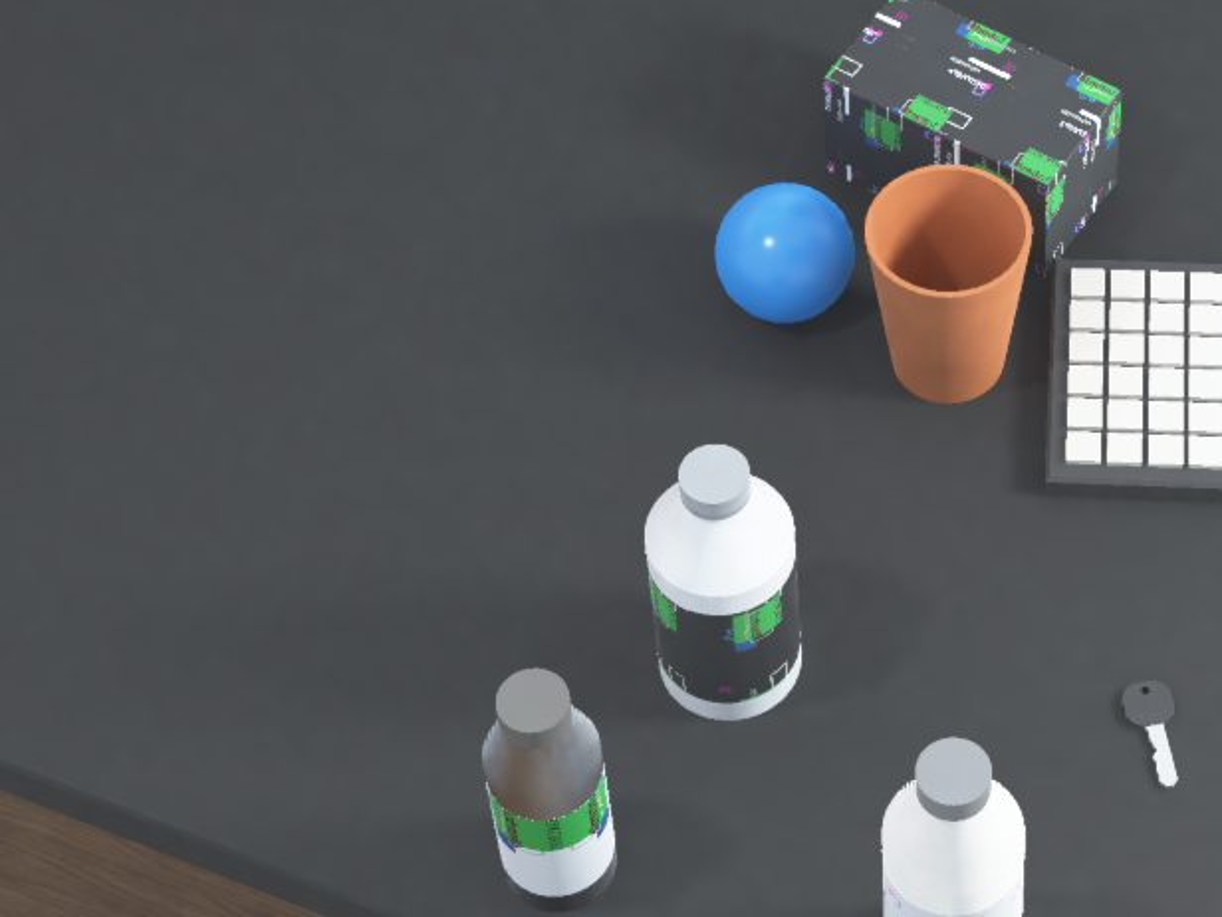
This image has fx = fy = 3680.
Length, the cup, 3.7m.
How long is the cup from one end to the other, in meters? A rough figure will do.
I think there's been a mix-up: it looks like 0.1m, not 3.7m.
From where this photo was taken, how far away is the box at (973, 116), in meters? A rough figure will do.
1.8m
